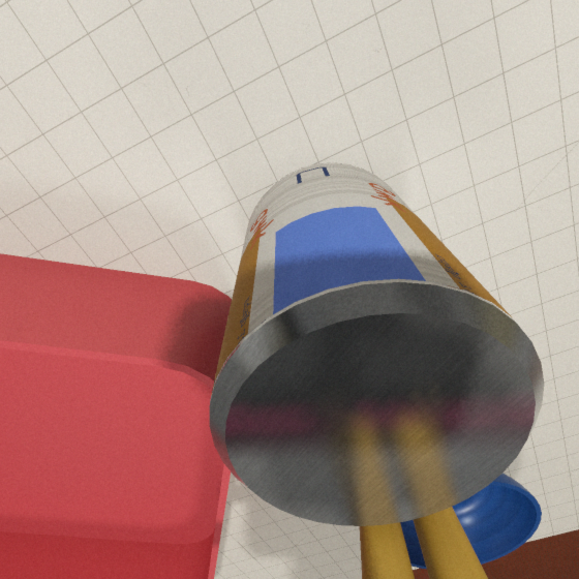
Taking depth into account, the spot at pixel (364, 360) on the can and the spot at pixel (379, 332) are 7 mm apart.
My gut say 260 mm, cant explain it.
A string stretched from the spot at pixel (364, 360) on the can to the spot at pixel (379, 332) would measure 7 mm.
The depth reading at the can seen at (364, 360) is 72 mm.
